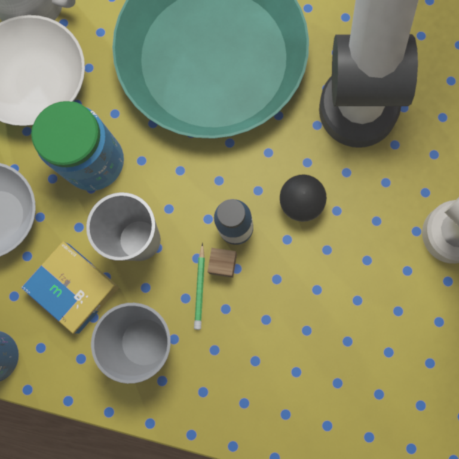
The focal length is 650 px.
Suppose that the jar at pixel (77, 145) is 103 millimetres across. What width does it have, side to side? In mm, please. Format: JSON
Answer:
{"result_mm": 103}
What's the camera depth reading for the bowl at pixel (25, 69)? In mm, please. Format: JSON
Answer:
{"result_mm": 1164}
